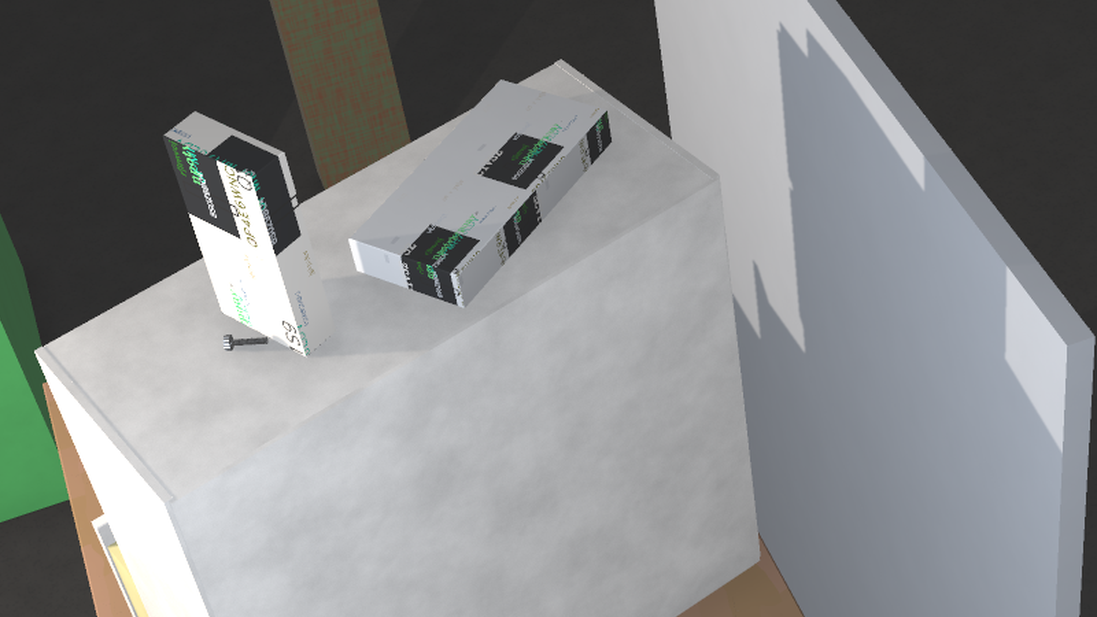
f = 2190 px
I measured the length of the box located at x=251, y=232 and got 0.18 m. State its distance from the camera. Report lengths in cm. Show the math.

Real size = 18.0 cm (given)
Edges: (215, 120), (291, 348)
Size in the image = √((291 - 215)² + (348 - 120)²) = 240 px
Depth = focal length × real size / size in the image = 2190 × 18.0 / 240 = 164.2 cm
